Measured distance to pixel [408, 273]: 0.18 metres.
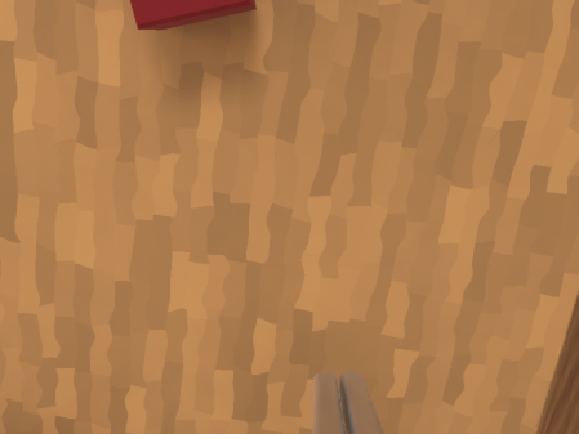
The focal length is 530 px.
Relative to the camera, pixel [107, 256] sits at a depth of 0.176 metres.
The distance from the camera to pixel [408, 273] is 0.18 metres.
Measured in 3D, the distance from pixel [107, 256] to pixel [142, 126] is 0.046 metres.
